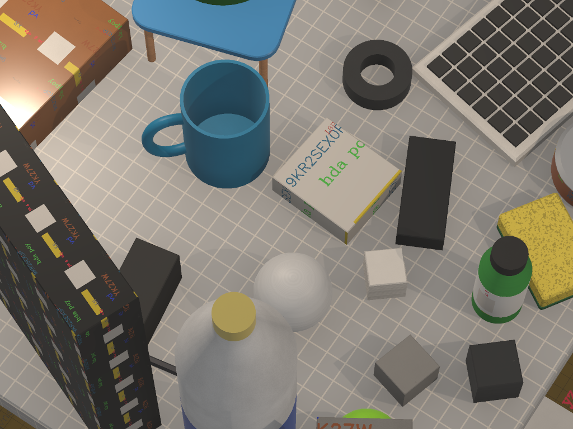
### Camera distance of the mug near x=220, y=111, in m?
That's 1.69 m.

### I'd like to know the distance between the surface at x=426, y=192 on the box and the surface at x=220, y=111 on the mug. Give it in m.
About 0.2 m, straight-line.

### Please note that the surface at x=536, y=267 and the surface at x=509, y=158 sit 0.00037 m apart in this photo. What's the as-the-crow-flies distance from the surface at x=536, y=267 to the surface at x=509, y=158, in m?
About 0.11 m, going by the photo. Is 0.00037 m a typo?

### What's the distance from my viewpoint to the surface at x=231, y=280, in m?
Depth: 1.63 m.

